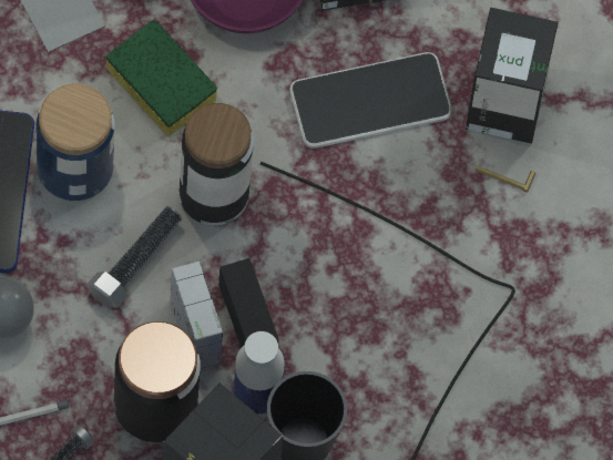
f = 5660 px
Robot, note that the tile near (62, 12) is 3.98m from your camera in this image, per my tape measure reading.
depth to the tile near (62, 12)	3.98m
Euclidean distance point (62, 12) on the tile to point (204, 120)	0.2m
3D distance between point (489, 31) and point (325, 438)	0.3m
